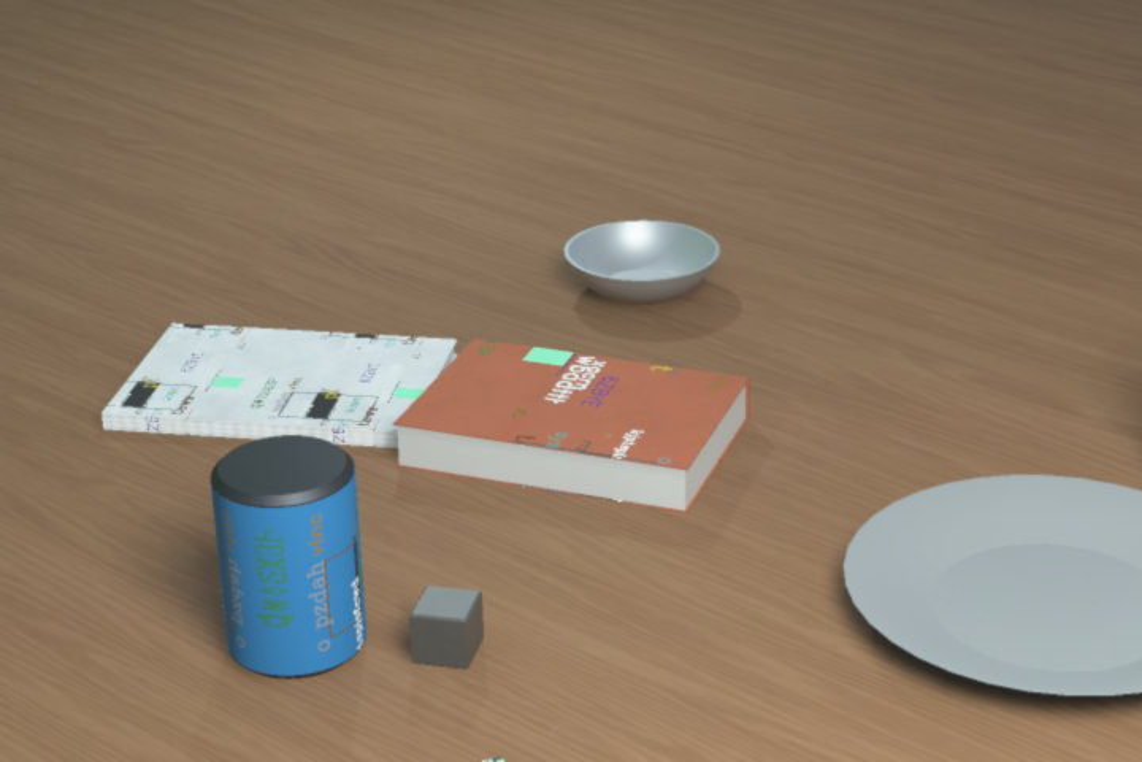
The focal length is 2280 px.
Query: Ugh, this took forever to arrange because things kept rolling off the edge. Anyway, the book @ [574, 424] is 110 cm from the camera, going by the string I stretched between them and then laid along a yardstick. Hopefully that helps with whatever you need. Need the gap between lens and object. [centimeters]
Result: 110 cm.
